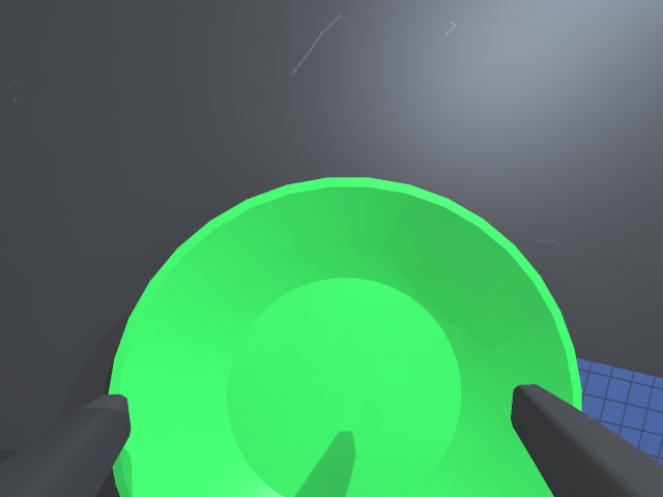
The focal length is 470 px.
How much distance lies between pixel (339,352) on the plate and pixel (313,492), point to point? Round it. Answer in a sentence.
The segment joining pixel (339,352) on the plate and pixel (313,492) has a length of 5 cm.

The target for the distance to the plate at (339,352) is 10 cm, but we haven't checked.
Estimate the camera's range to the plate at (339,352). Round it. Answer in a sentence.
The plate at (339,352) sits 17 cm from the camera.

